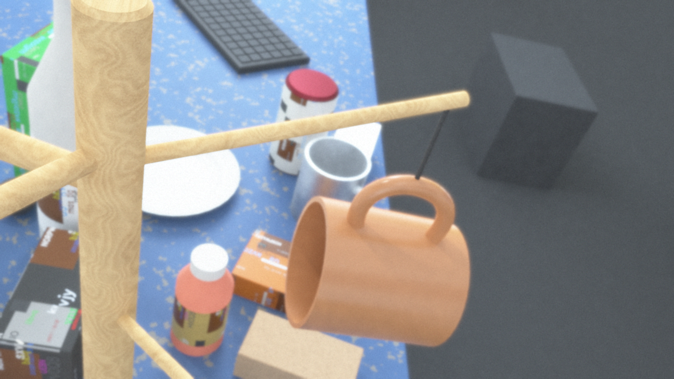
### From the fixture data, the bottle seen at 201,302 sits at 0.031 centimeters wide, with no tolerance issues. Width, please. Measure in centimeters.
That 0.031 centimeters doesn't fit this picture. I'd estimate 4.7 centimeters.

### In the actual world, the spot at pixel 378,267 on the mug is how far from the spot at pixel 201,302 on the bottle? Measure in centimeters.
About 25.2 centimeters

